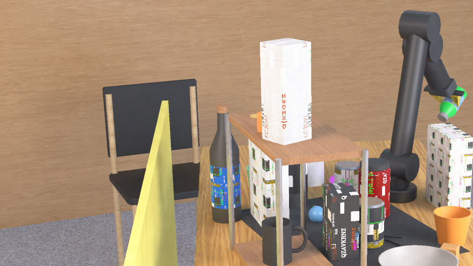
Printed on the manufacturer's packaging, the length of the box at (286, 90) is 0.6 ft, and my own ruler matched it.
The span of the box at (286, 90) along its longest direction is 0.6 ft.
